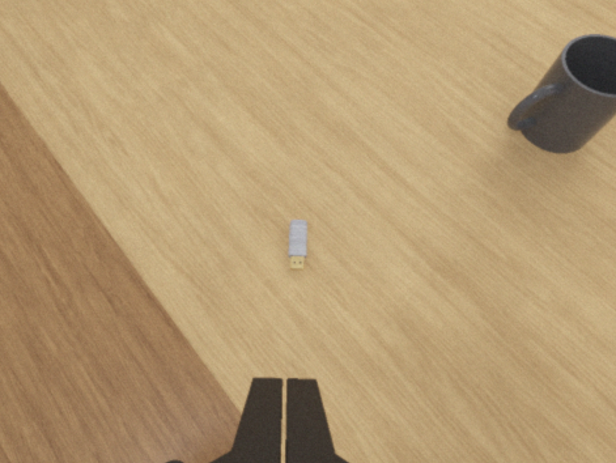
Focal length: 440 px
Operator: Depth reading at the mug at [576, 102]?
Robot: about 40.4 cm
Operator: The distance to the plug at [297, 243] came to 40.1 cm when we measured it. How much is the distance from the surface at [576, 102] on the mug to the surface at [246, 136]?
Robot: about 30.7 cm
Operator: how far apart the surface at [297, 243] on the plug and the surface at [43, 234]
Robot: about 110.7 cm
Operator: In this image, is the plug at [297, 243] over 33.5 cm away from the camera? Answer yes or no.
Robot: yes
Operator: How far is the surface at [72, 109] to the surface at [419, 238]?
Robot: about 39.5 cm
